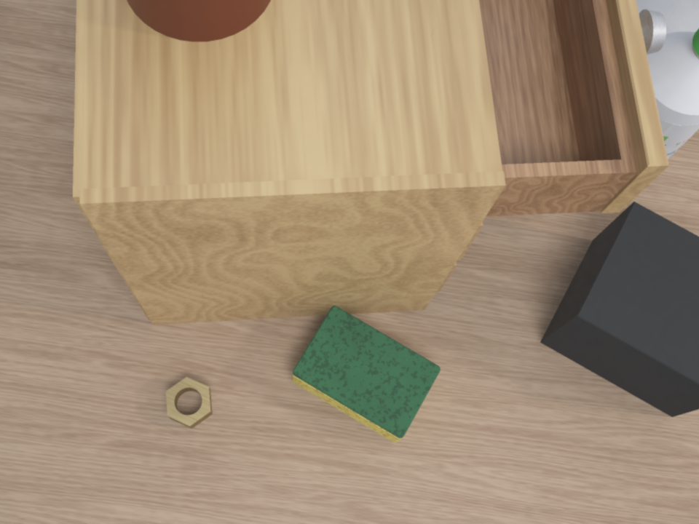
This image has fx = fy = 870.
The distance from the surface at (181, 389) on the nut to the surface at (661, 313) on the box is 0.35 metres.
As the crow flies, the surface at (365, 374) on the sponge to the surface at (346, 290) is 0.07 metres.
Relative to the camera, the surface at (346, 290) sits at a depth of 0.63 metres.
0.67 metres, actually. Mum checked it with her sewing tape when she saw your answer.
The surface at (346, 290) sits 0.67 metres from the camera.
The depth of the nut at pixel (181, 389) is 0.7 metres.
